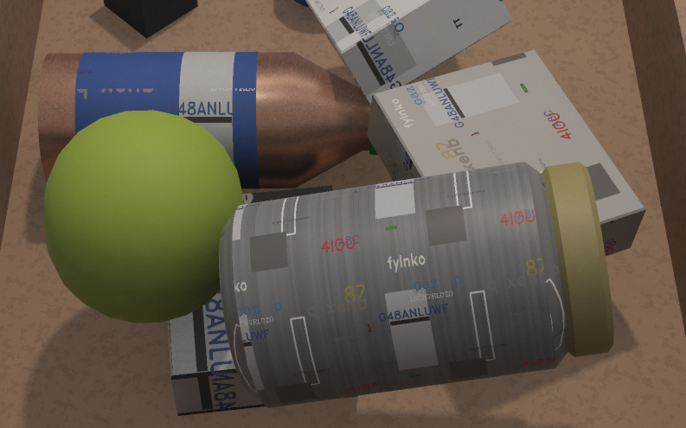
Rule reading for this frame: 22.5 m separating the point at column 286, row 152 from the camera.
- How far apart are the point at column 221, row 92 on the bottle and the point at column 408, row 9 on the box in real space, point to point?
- approximately 3.3 inches
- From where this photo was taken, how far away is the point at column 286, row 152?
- About 22.5 inches, going by the photo. Is 22.5 m a typo?
